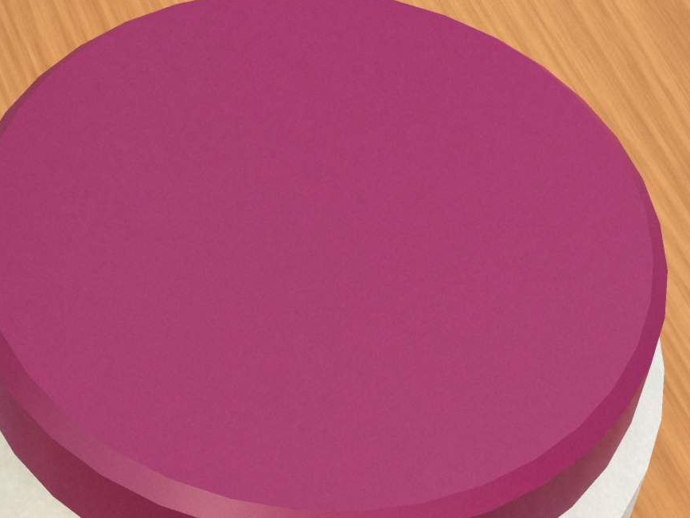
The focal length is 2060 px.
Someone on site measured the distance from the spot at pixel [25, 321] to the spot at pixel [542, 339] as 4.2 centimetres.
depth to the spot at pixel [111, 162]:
17.7 centimetres
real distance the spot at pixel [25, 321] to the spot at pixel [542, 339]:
4.2 centimetres
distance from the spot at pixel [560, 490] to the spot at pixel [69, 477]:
3.9 centimetres
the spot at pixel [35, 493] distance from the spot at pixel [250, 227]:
2.8 centimetres
